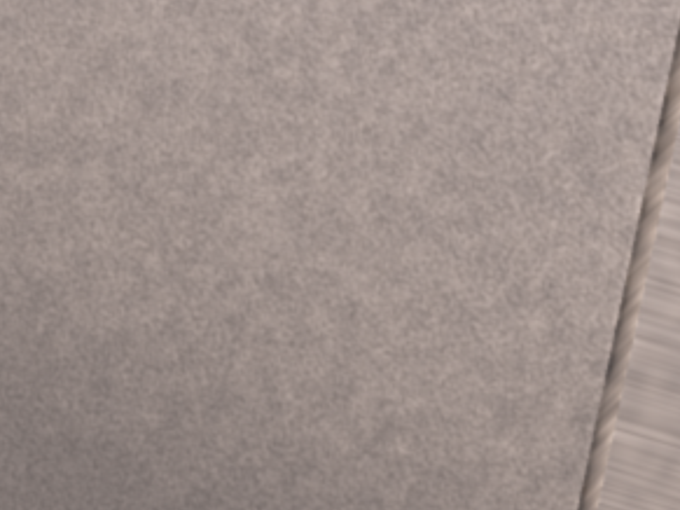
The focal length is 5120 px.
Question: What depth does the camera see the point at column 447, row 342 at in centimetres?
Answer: Approx. 64.2 cm

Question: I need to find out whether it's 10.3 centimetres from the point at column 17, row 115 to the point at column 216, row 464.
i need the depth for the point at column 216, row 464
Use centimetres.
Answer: Approx. 67.7 cm

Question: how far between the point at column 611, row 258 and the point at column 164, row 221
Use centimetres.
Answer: Approx. 6.9 cm

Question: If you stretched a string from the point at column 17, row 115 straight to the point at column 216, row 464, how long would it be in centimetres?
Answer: Approx. 5.4 cm

